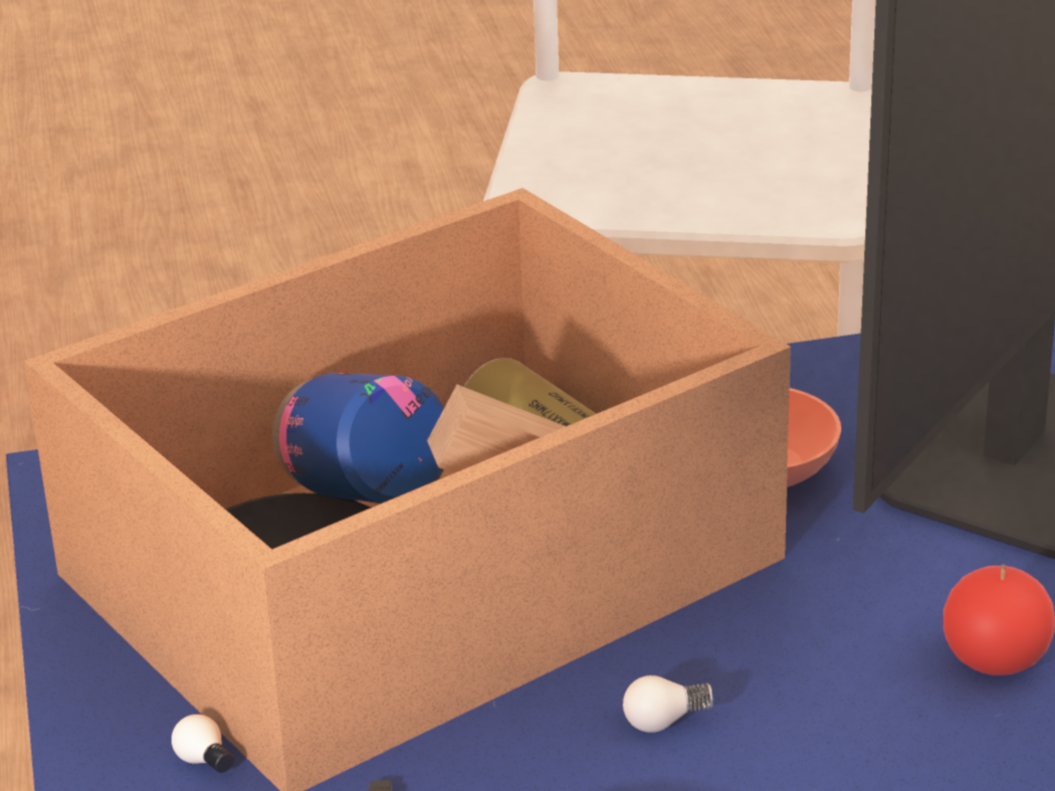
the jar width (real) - 0.3 feet
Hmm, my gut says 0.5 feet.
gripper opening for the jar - 0.3 feet
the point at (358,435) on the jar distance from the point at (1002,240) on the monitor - 1.4 feet
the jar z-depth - 5.3 feet
